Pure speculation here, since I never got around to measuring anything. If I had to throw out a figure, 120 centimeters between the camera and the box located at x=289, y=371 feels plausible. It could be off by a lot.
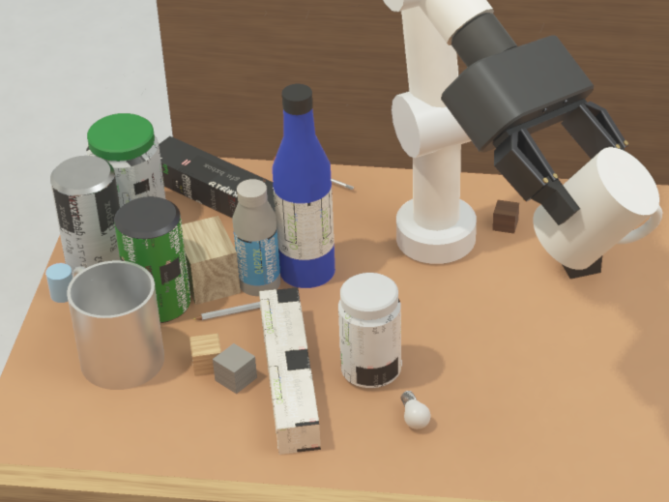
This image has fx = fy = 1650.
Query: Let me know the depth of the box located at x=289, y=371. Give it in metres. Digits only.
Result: 1.61
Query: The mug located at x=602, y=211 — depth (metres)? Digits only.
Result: 1.36
